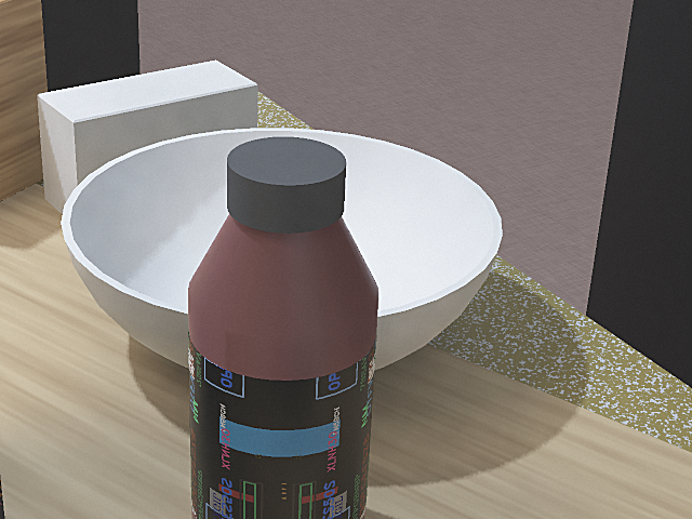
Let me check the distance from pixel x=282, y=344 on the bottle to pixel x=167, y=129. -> 25.3 cm.
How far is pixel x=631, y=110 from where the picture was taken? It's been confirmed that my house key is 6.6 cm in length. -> 86.9 cm.
